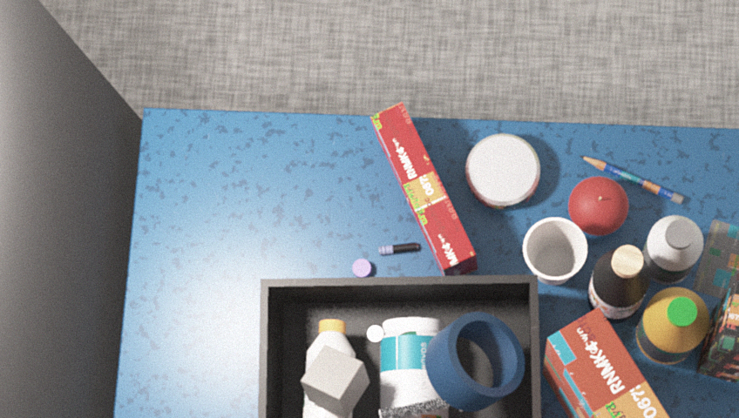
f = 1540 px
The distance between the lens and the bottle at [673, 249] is 1.63 m.
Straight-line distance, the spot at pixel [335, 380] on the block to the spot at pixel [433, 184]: 0.25 m.
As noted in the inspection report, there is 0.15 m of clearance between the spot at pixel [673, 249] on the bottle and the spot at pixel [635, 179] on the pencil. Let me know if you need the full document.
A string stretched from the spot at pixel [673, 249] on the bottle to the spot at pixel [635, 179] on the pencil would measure 0.15 m.
